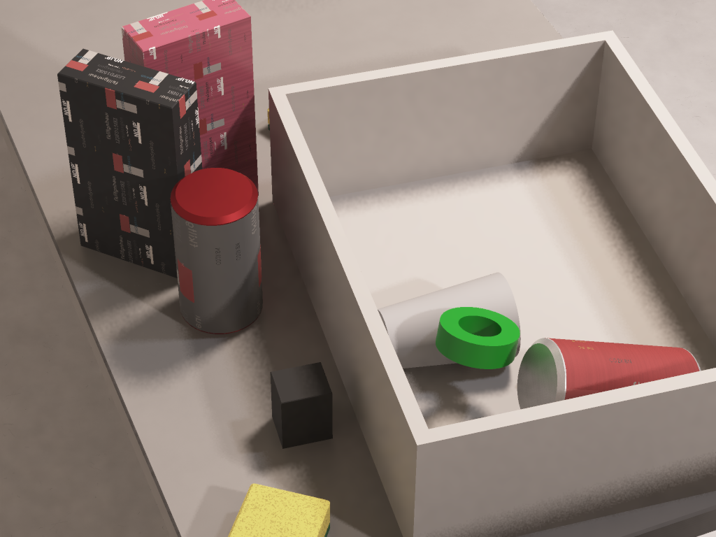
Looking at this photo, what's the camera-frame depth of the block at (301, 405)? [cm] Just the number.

126

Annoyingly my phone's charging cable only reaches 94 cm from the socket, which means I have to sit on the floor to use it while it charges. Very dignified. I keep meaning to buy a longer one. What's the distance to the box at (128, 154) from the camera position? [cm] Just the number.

135

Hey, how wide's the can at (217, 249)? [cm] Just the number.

6

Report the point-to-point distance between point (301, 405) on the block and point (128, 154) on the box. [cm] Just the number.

25

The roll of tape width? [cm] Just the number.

6

